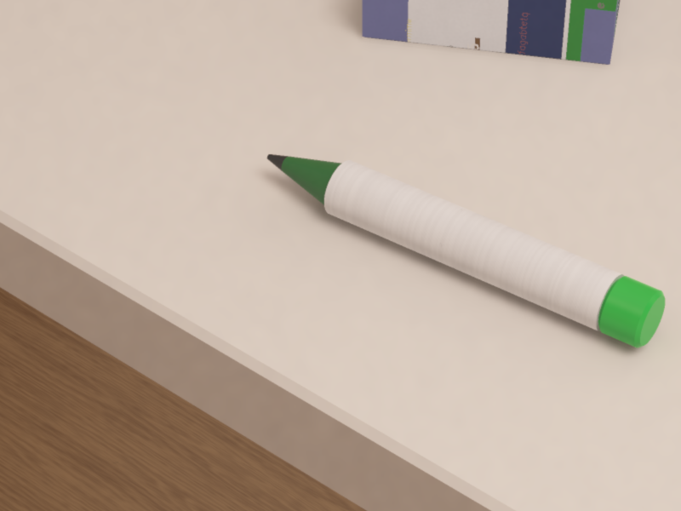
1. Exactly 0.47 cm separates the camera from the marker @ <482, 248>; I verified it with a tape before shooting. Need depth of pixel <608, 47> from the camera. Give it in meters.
Roughly 0.544 meters.
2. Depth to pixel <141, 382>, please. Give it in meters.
Roughly 1.397 meters.
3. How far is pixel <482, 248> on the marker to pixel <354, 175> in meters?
Roughly 0.041 meters.
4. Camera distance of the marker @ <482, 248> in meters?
About 0.47 meters, going by the photo. Is 0.47 cm a typo?
